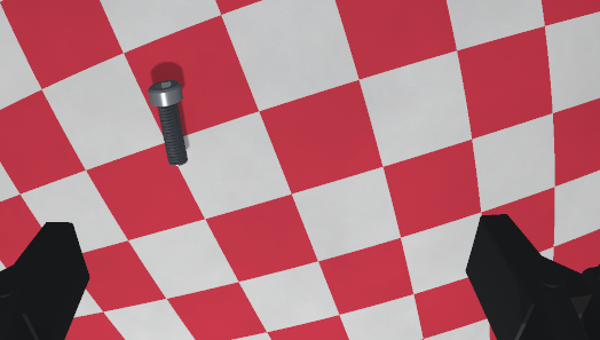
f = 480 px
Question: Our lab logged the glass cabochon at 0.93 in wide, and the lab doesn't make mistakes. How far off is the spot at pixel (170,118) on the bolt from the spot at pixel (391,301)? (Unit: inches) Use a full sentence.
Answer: The segment joining the spot at pixel (170,118) on the bolt and the spot at pixel (391,301) has a length of 7.1 in.

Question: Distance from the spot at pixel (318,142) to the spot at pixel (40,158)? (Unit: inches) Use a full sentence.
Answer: In the real scene, the spot at pixel (40,158) and the spot at pixel (318,142) are separated by 5.9 in, point to point.

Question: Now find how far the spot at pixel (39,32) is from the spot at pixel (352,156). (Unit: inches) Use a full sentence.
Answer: Measured point to point, the spot at pixel (352,156) and the spot at pixel (39,32) are 6.6 in apart.

